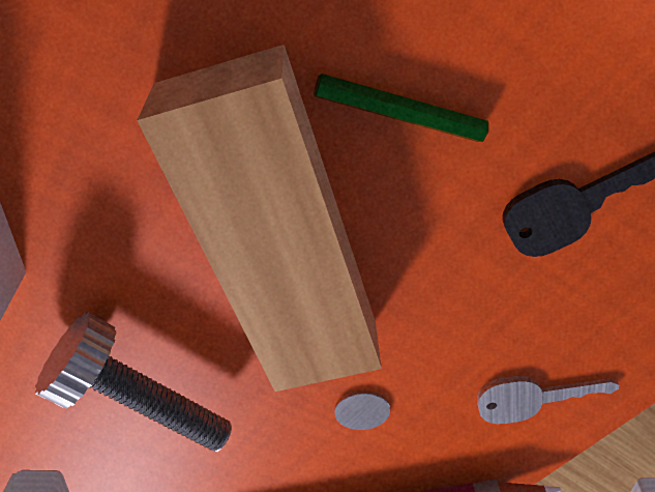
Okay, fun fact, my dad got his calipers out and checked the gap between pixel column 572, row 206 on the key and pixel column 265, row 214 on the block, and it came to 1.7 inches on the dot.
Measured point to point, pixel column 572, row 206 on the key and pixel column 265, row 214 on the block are 1.7 inches apart.
